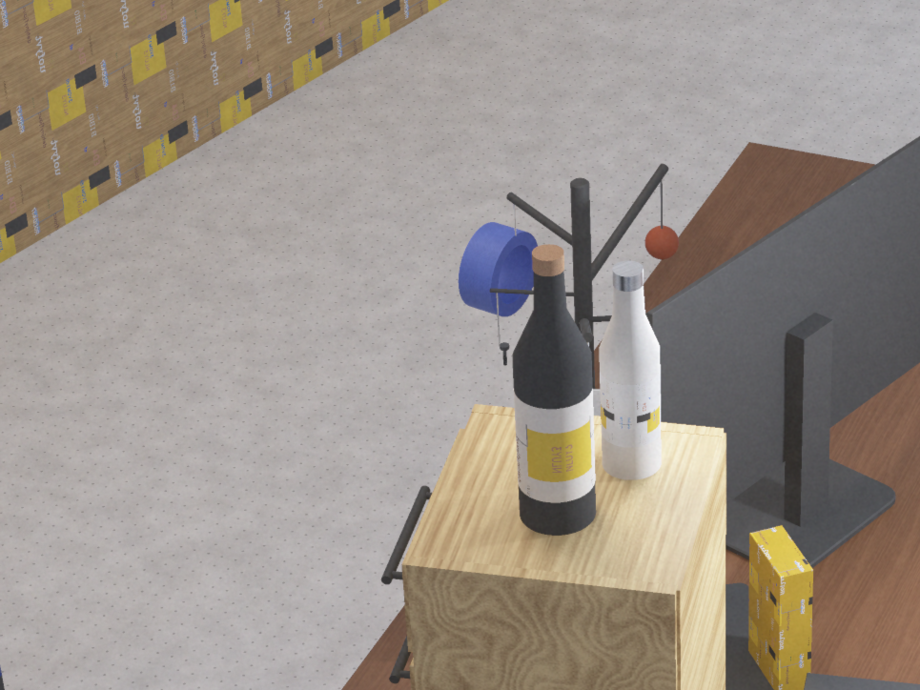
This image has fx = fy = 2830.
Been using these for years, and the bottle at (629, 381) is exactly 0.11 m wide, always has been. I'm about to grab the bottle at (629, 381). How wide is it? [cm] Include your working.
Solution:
Physical size = 11.0 cm (from the question)
No estimate is needed, so the answer is 11.0 cm.
